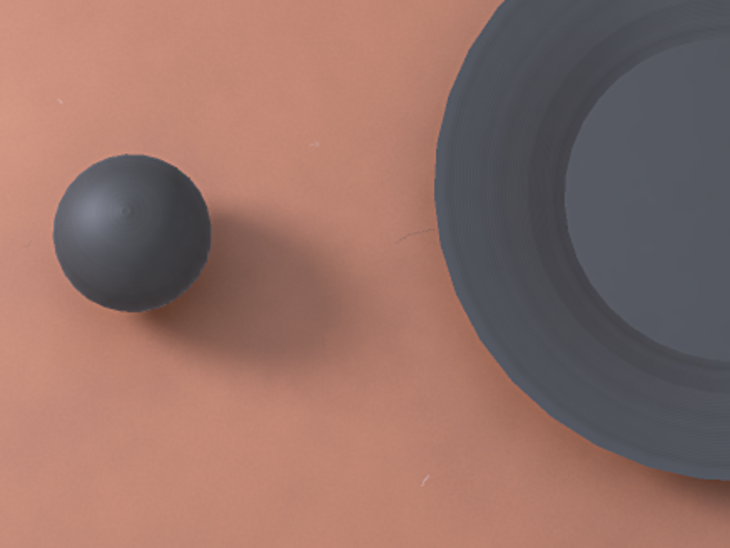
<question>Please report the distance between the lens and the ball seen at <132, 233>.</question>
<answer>The z-distance from the camera to the ball seen at <132, 233> is 0.99 m.</answer>
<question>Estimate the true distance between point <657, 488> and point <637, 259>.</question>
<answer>The direct distance between point <657, 488> and point <637, 259> works out to 0.063 m.</answer>
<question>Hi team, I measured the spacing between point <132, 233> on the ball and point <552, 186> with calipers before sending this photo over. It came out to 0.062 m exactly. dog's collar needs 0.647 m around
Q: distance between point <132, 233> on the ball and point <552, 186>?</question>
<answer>The 3D distance between point <132, 233> on the ball and point <552, 186> comes to 0.062 m.</answer>
